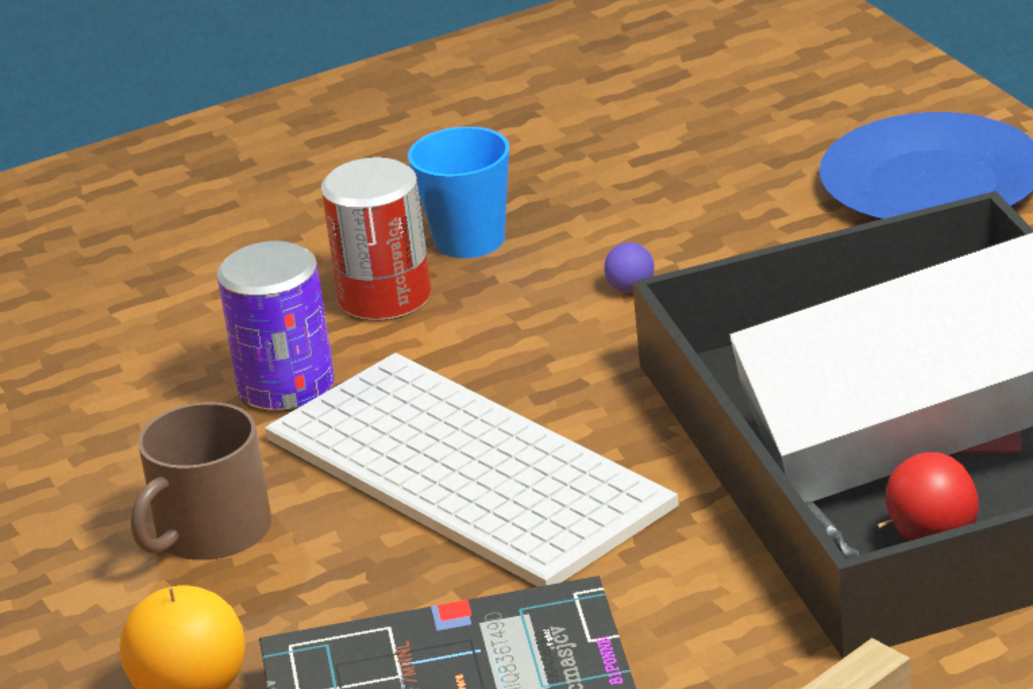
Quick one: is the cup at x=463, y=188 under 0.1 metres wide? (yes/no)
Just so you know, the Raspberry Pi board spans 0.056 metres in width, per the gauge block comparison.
Yes.
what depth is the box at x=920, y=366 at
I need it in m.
Looks like 2.15 metres.
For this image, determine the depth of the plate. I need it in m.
Maybe 2.57 metres.
